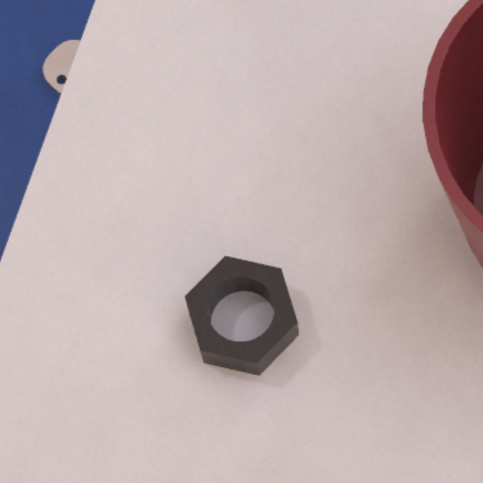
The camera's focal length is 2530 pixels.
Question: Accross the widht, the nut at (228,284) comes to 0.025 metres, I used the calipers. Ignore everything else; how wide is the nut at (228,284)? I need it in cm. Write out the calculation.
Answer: Physical size ≈ 2.5 cm, as given
Answer: 2.5 cm
